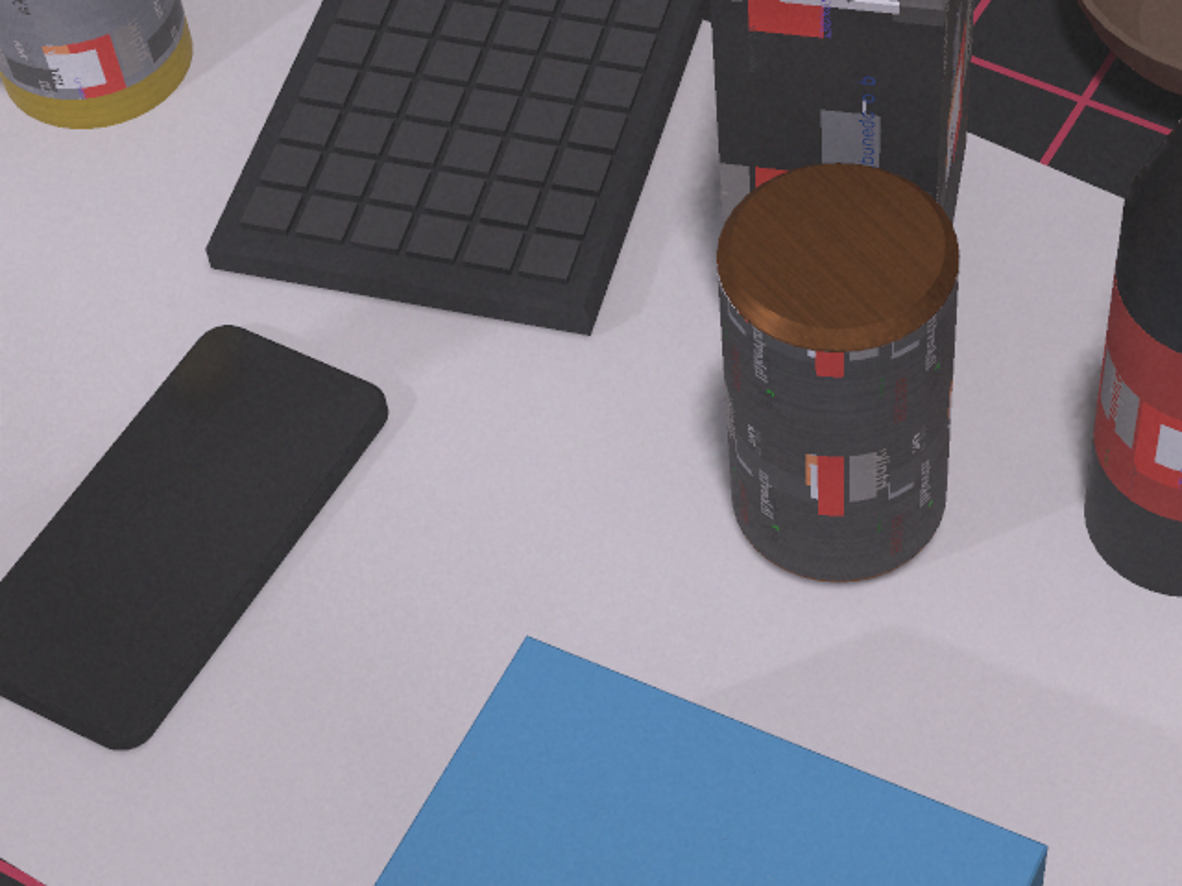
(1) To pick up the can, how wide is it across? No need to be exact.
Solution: 6 centimeters
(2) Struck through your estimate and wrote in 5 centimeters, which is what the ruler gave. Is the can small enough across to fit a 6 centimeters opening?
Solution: Yes
